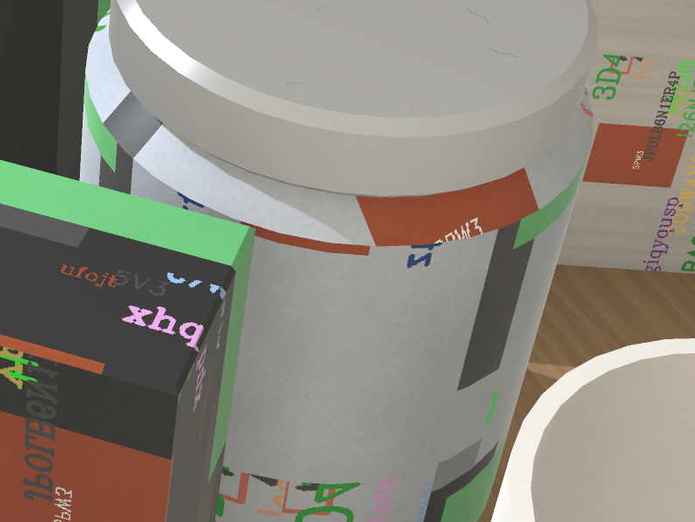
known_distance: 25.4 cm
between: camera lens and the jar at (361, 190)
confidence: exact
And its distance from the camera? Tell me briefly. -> It's 25.4 cm, as stated.
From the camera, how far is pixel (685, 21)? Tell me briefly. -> 36 cm.
